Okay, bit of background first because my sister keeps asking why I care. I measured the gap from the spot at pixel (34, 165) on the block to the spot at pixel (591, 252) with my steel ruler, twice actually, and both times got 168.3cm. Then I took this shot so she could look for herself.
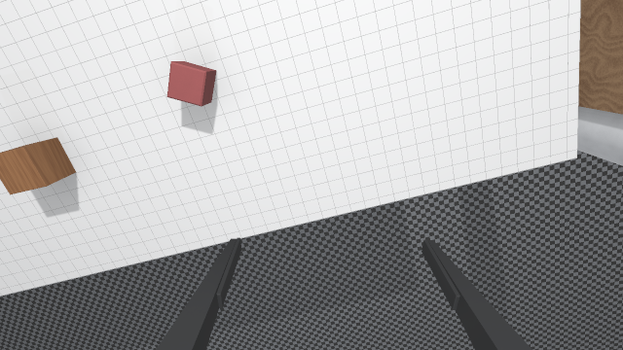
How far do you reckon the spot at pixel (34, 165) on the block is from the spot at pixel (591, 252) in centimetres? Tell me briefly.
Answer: 168.3 centimetres
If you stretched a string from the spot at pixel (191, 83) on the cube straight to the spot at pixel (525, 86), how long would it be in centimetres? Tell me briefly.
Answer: I get 32.3 centimetres.
